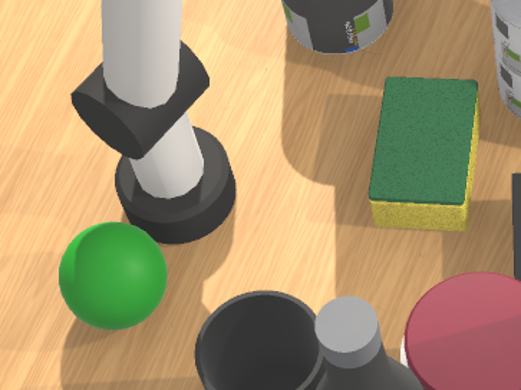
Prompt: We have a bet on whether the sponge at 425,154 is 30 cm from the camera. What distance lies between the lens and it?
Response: 114.7 cm

